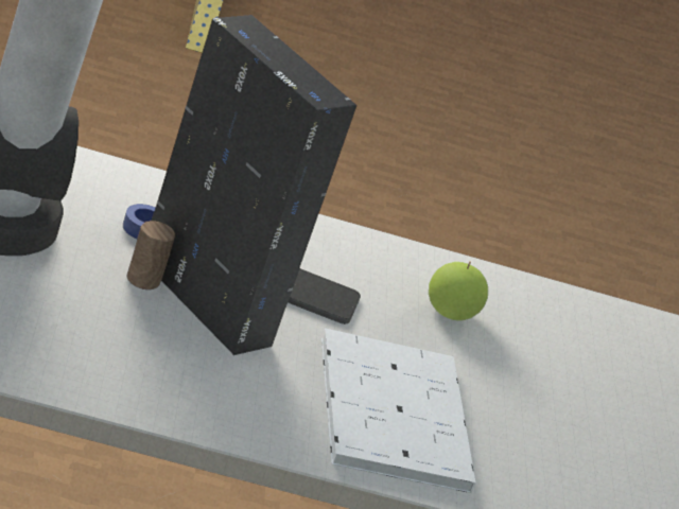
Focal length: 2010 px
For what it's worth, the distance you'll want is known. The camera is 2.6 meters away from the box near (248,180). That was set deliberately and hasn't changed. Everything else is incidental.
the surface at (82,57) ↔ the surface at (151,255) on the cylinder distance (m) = 0.29
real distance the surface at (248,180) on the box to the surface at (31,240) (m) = 0.33
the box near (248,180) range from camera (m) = 2.6
